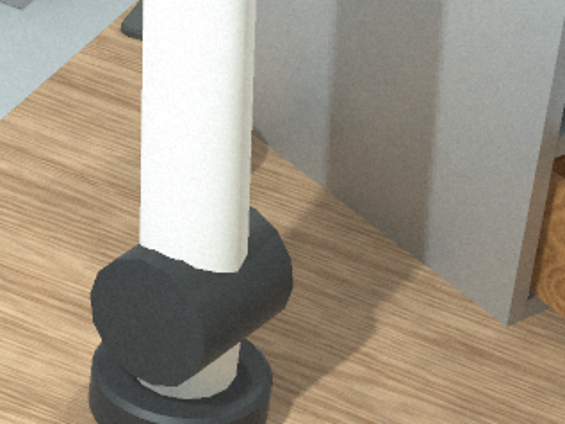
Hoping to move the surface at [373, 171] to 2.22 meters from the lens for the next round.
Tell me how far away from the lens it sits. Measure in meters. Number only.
2.5
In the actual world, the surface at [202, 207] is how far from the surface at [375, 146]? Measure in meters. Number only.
0.33
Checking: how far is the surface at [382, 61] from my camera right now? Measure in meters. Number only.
2.46
